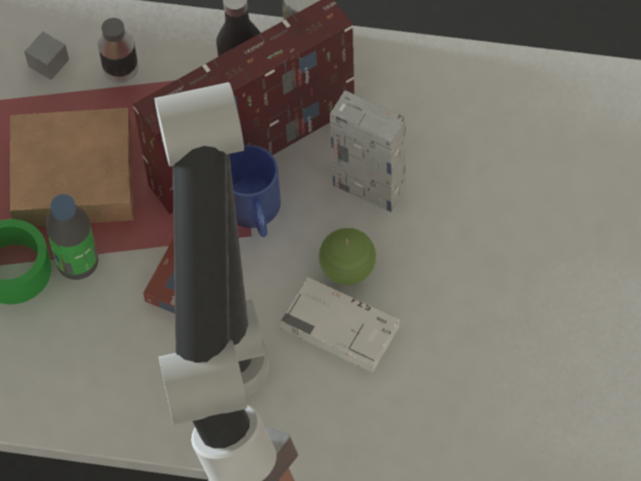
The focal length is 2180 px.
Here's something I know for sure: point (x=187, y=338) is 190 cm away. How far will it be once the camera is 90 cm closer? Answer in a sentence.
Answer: Going by the figure you gave, it's 100 cm.
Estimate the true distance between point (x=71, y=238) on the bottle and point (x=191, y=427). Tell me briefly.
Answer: Straight line: 24 cm.
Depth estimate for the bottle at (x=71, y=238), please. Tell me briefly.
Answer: 238 cm.
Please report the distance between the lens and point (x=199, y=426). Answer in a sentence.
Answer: That's 193 cm.
